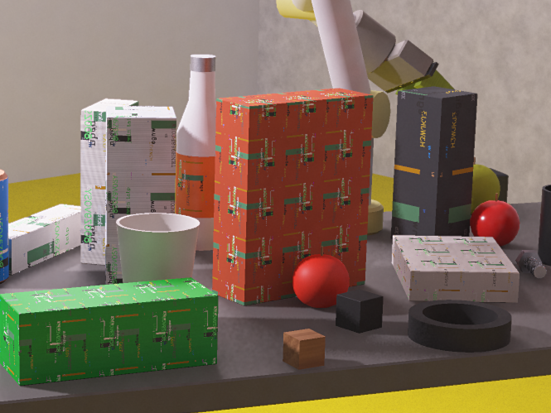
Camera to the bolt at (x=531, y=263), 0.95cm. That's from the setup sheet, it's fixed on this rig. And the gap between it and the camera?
Roughly 187cm. The 0.95cm figure must have the wrong number or unit.

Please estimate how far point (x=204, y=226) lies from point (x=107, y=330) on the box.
48cm

